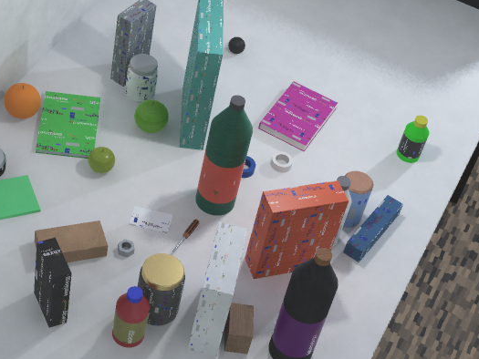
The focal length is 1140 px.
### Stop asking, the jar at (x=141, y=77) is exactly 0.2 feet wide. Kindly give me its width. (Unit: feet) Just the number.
0.2

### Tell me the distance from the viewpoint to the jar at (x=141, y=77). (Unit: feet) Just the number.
7.5

